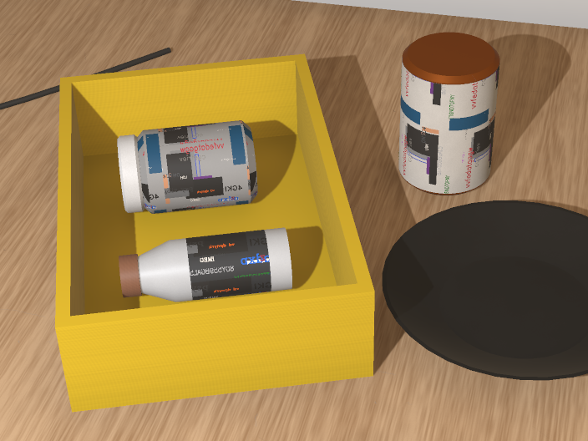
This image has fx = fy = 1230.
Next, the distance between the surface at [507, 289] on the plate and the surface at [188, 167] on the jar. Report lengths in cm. 25.2 centimetres
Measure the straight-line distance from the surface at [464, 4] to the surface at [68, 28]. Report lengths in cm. 38.9 centimetres
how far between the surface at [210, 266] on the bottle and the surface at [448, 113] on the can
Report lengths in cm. 21.9 centimetres
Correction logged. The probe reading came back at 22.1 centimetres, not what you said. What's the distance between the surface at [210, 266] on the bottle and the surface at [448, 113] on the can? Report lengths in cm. 22.1 centimetres
